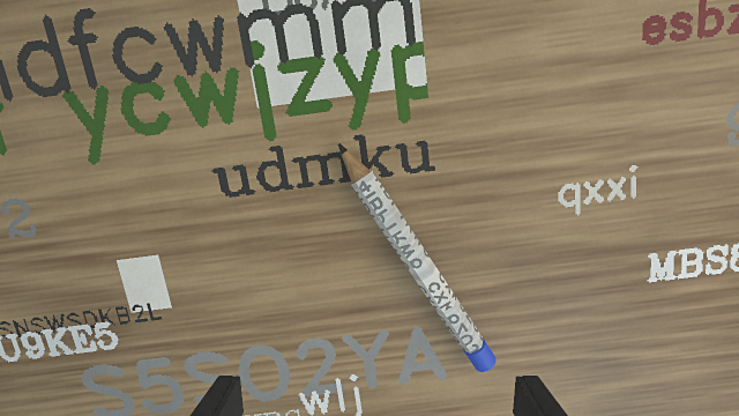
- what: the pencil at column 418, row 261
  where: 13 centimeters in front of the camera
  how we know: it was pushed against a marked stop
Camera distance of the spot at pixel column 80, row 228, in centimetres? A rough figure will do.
14 centimeters
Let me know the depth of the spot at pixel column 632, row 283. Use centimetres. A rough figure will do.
14 centimeters
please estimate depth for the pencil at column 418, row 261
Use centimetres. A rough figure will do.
13 centimeters
